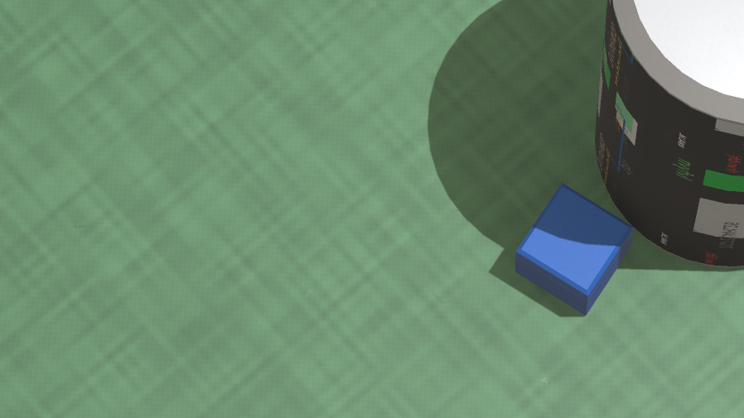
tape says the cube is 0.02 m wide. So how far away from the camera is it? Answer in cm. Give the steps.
Real size ≈ 2.0 cm, as given
Opposite edges: (534, 224), (613, 273)
Size in the image = sqrt((613 - 534)^2 + (273 - 224)^2) = 93 px
Focal length ≈ 3250 px
Distance = focal length * real size / size in the image = 3250 * 2.0 / 93 = 69.9 cm
